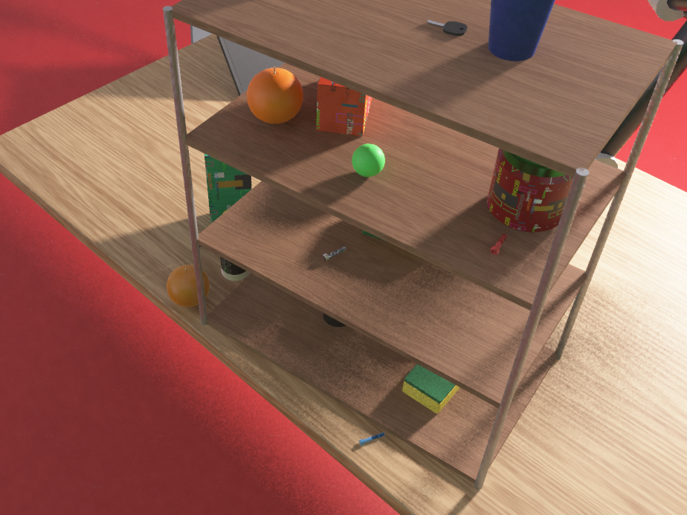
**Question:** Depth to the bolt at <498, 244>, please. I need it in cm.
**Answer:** 89.4cm

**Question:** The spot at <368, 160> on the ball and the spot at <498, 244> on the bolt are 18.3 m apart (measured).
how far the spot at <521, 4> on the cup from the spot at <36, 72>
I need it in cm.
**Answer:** 262cm

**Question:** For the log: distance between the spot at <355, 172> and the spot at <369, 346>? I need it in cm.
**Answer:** 36.5cm

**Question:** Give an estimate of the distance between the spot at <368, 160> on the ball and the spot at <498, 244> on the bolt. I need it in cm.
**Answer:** I think there's been a mix-up: it looks like 18.3cm, not 18.3 m.

